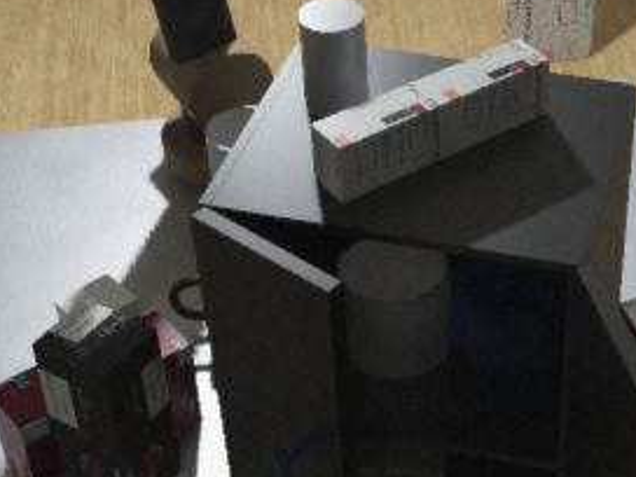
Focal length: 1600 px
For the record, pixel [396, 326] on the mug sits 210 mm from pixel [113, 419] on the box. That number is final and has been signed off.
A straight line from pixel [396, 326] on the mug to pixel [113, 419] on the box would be 210 mm long.
